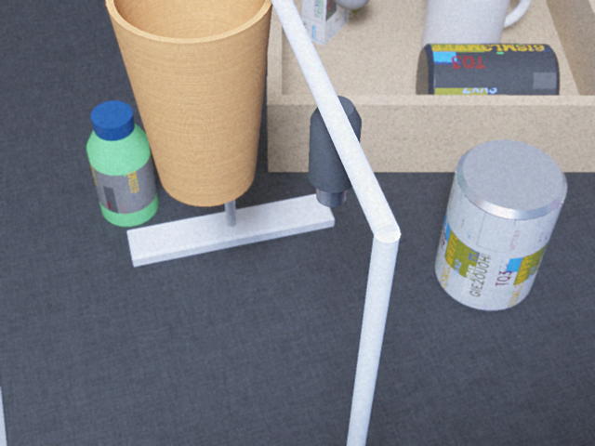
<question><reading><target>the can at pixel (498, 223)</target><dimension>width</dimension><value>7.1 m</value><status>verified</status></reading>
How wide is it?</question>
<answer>I think there's been a mix-up: it looks like 7.1 cm, not 7.1 m.</answer>
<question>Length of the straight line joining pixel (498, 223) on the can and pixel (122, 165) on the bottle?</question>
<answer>27.4 cm.</answer>
